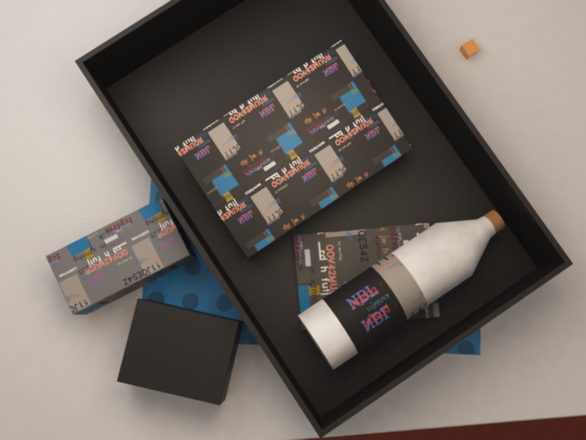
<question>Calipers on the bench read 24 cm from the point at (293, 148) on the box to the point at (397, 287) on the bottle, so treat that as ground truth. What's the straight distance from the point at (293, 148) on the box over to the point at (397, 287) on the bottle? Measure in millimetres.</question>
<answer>240 mm.</answer>
